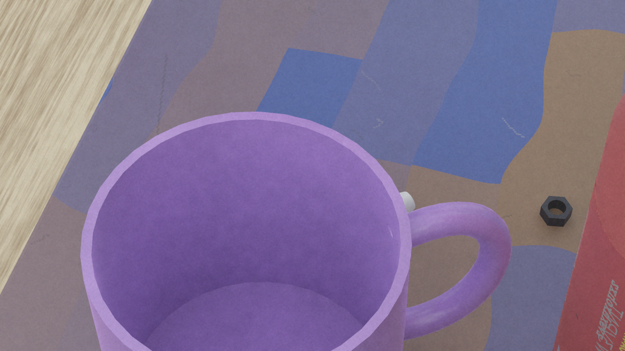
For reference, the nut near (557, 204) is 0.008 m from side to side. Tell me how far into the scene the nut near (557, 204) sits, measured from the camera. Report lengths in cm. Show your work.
Real size ~ 0.8 cm (your figure)
Edge pixels: (540, 210), (571, 212)
Size in the image = sqrt((571 - 540)**2 + (212 - 210)**2) = 31 px
Focal length ~ 1400 px
Depth = focal length * real size / size in the image = 1400 * 0.8 / 31 = 36.1 cm
